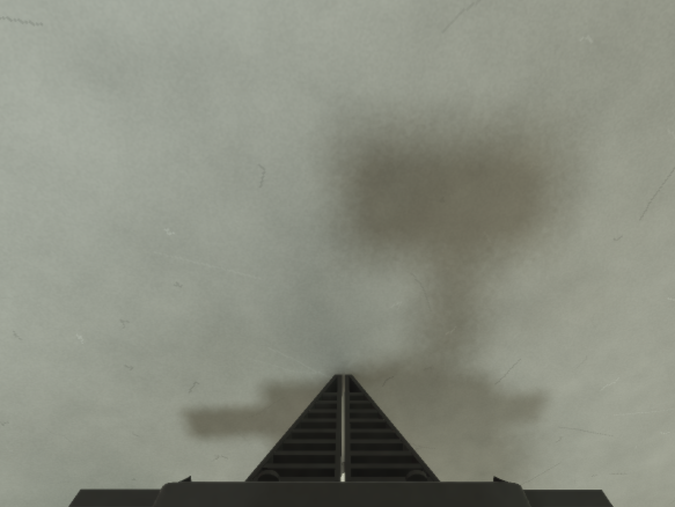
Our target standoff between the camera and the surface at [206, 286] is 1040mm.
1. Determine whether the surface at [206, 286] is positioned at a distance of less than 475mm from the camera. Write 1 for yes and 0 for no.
1
